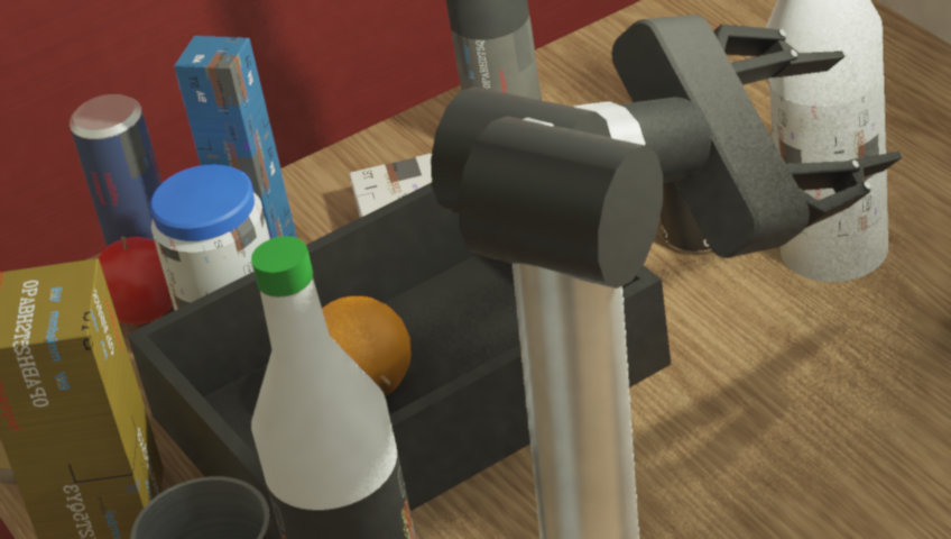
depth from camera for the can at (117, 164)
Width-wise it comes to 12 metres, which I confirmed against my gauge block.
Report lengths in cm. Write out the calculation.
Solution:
12 metres can't be right, so I'll go by the picture.
Real size ≈ 5.1 cm
Edge pixels: (87, 179), (155, 159)
Apparent size = √((155 - 87)² + (179 - 159)²) = 71 px
Focal length ≈ 2230 px
Depth = focal length × real size / apparent size = 2230 × 5.1 / 71 = 160.2 cm
